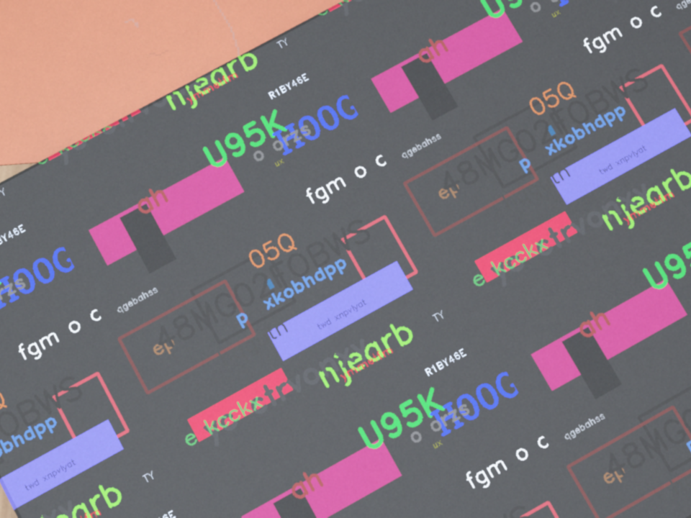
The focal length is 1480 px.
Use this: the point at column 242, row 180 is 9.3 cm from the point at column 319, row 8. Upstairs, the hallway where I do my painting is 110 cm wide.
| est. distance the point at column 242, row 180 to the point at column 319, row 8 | 9.3 cm. |
